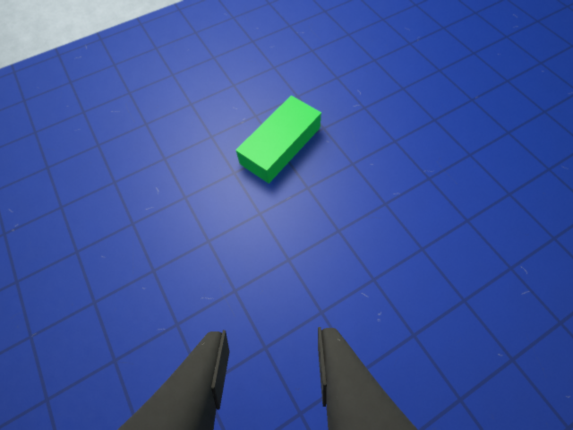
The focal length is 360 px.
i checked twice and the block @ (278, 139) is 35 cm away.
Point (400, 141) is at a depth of 37.3 cm.
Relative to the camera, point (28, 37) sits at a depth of 177.3 cm.
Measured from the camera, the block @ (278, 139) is 35 cm away.
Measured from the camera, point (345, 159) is 36.5 cm away.
